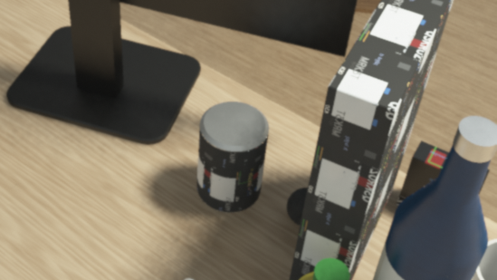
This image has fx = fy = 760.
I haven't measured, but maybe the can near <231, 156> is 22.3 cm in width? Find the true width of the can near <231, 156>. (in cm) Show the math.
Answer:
Depth ≈ 81.2 cm
Edge pixels: (199, 155), (265, 158)
Apparent size = √((265 − 199)² + (158 − 155)²) = 66 px
Physical size = depth × apparent size / focal length = 81.2 × 66 / 760 = 7.1 cm
